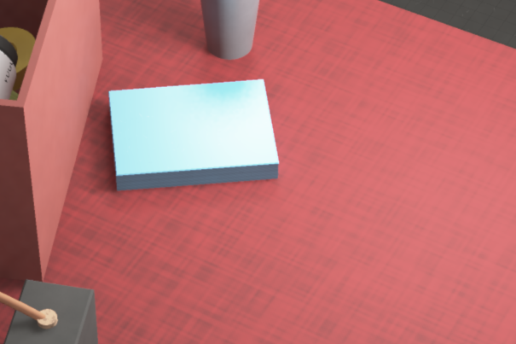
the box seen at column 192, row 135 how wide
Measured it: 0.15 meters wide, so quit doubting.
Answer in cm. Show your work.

Real size: about 15.0 cm (your figure)
So the width is 15.0 cm.
